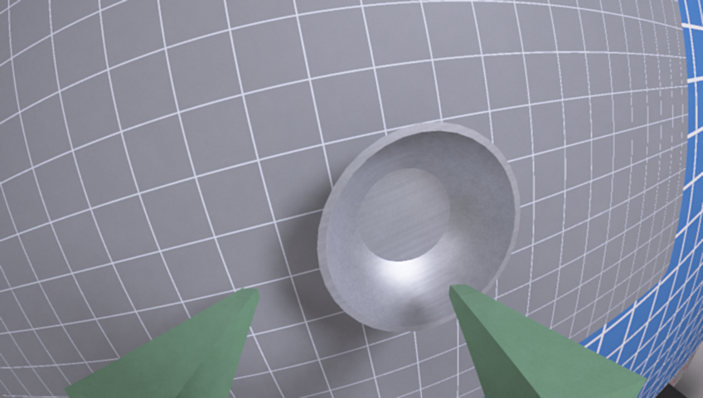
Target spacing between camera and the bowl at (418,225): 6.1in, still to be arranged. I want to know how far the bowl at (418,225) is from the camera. 5.9in
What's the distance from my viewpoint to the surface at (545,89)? 6in
